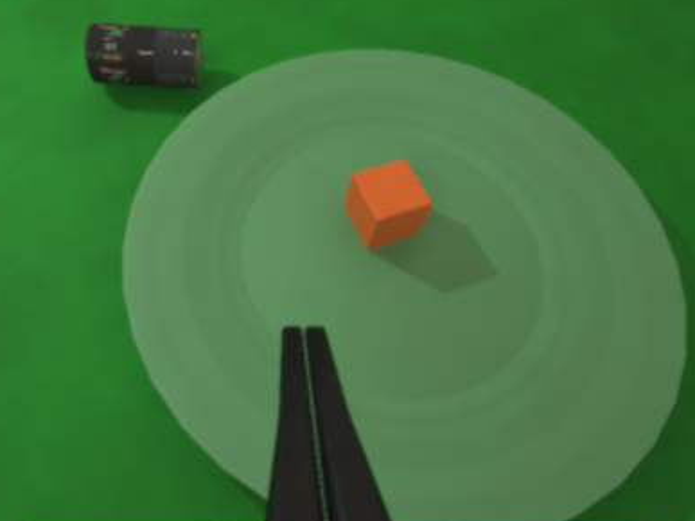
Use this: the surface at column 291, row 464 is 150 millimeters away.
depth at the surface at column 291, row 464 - 150 millimeters
